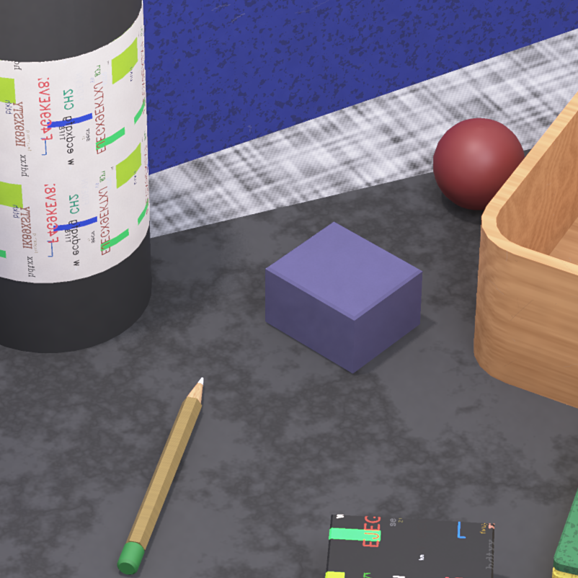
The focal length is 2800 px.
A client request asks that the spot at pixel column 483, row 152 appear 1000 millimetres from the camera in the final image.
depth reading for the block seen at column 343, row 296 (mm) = 1206
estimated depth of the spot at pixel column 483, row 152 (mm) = 1277
